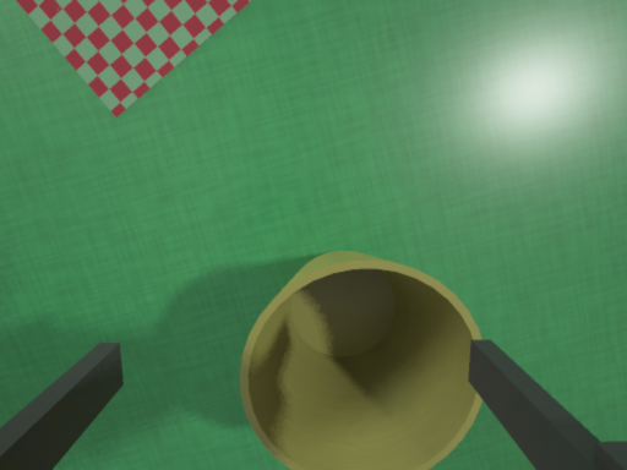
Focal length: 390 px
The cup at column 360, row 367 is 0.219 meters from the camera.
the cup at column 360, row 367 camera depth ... 0.219 meters.
